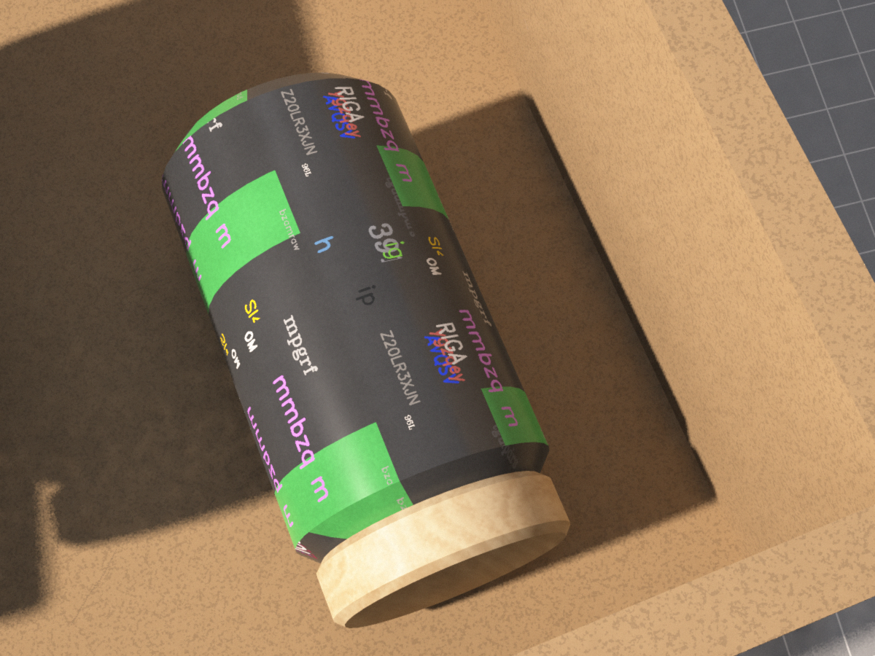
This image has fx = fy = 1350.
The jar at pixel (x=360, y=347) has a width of 6.1 cm.
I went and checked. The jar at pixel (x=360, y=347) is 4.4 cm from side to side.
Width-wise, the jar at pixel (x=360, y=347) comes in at 4.4 cm.
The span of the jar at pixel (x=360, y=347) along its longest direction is 9.3 cm.
